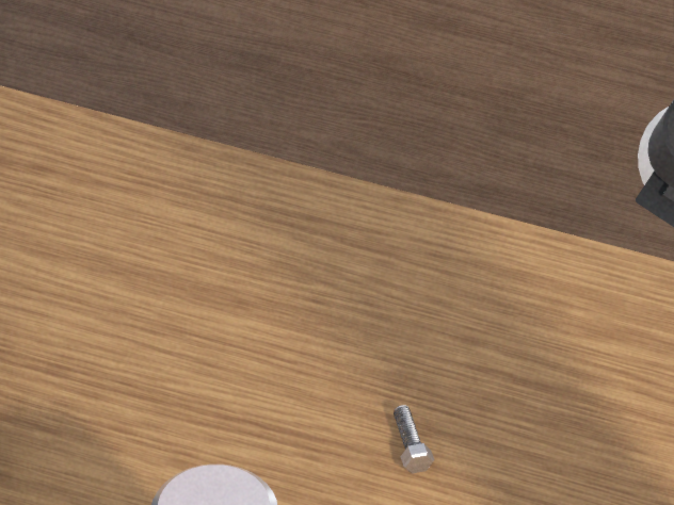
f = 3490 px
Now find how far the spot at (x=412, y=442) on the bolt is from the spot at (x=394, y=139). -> 1.28 meters.
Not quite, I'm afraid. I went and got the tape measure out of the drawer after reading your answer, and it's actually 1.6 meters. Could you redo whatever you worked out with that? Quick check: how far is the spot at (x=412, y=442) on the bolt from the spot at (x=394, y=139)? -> 1.6 meters.
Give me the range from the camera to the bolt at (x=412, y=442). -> 2.46 meters.
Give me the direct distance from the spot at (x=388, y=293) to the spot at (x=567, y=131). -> 1.49 meters.
